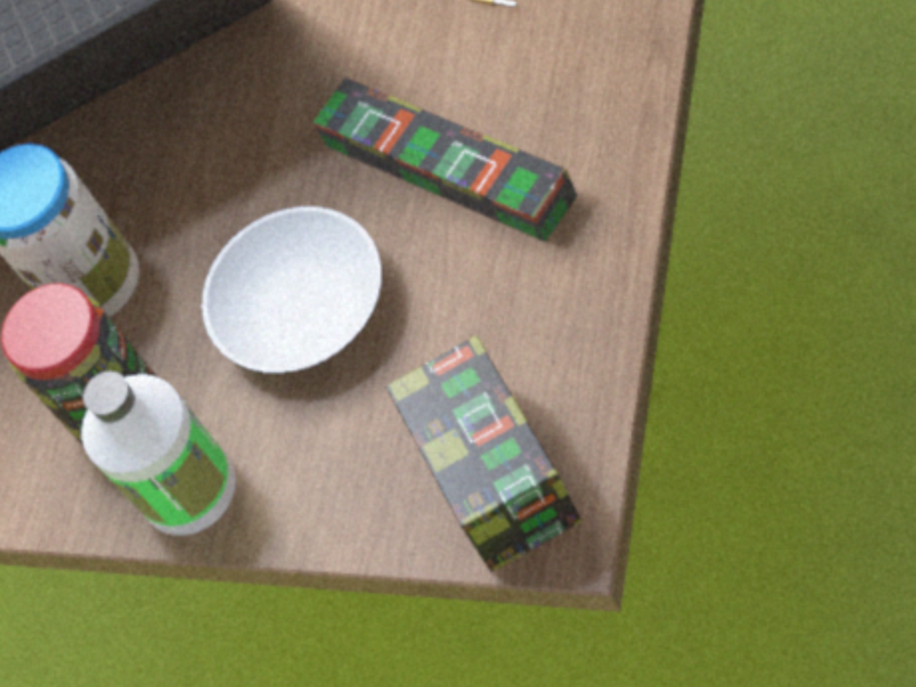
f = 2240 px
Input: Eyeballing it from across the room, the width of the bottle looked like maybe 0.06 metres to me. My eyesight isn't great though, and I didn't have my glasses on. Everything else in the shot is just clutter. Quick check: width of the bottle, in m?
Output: roughly 0.07 m
